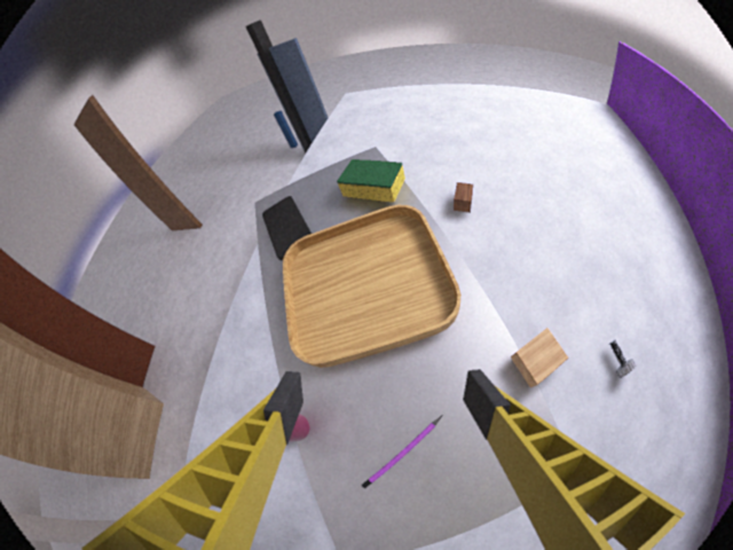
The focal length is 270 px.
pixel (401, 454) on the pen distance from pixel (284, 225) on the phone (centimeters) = 42
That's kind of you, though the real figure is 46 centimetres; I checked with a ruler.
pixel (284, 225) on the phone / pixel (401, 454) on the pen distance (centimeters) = 46
